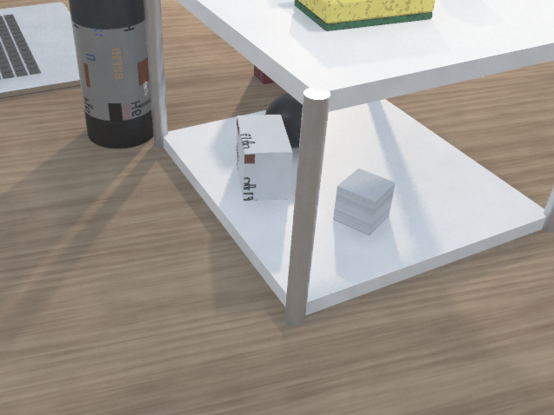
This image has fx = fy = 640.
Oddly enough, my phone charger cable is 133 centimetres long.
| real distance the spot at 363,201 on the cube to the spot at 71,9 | 39 centimetres |
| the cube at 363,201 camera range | 64 centimetres |
